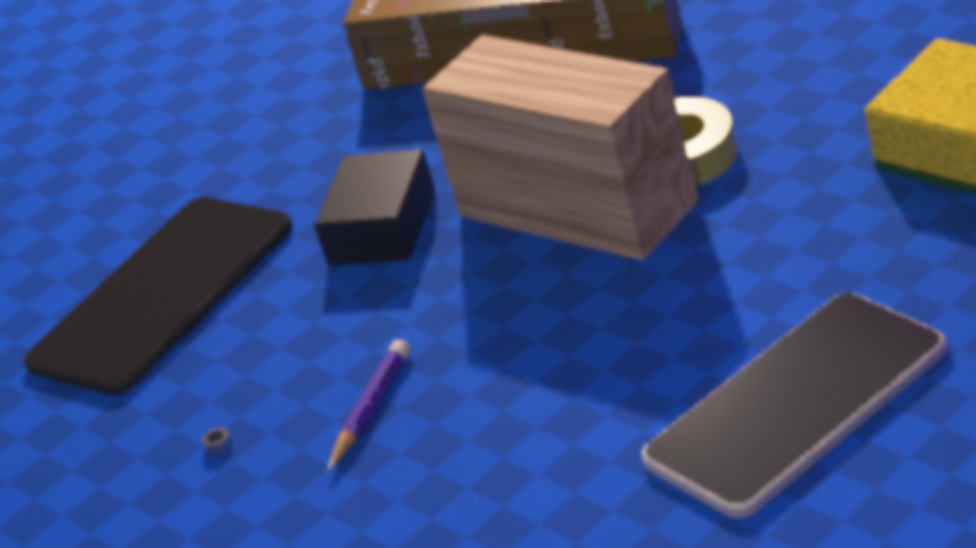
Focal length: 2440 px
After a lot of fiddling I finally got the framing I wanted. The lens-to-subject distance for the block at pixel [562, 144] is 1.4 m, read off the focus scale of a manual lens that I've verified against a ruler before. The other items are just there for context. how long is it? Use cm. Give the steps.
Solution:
Depth ≈ 140.0 cm (given)
Endpoints: (431, 119), (690, 171)
Apparent span = √((690 − 431)² + (171 − 119)²) = 264 px
True span = depth × apparent span / focal length = 140.0 × 264 / 2440 = 15.1 cm
